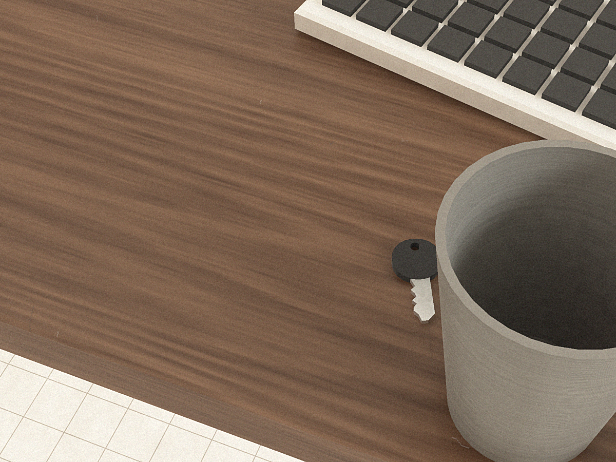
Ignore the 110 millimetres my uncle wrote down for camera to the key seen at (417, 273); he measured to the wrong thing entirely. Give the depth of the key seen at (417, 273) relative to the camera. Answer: approximately 413 millimetres
